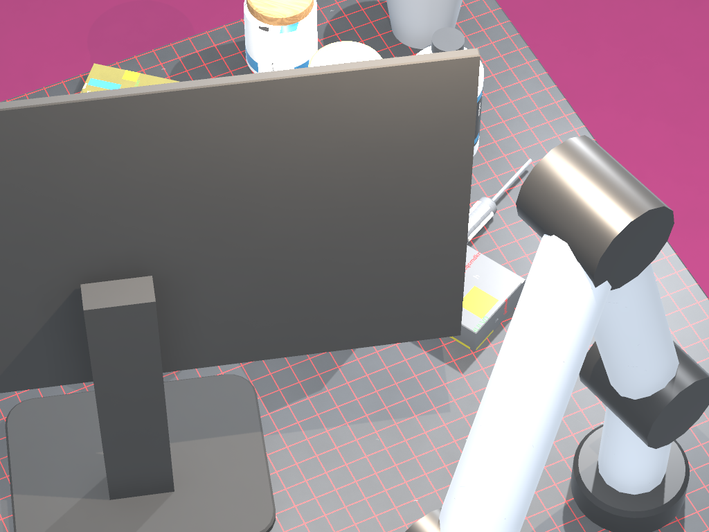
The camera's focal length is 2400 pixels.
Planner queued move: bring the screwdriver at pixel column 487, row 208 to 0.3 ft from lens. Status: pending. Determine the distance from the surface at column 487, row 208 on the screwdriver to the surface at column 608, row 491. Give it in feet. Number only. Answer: 1.1
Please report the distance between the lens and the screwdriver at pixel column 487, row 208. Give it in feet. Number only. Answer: 7.3
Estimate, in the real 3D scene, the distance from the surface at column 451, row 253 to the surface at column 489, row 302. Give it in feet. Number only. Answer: 0.9
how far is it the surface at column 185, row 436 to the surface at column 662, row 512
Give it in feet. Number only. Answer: 1.4
